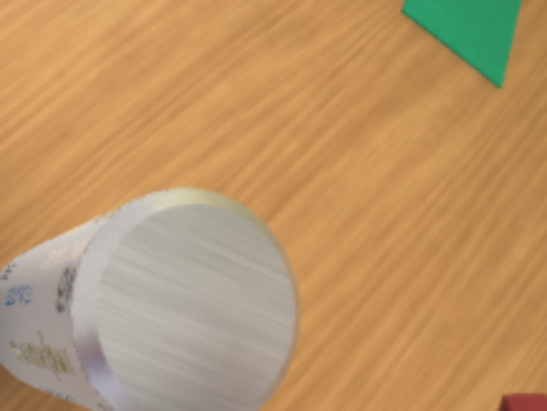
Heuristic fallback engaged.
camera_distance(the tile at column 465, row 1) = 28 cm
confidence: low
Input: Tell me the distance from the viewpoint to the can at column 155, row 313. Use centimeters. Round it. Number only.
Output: 15
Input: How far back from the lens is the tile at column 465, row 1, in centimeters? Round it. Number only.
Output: 40
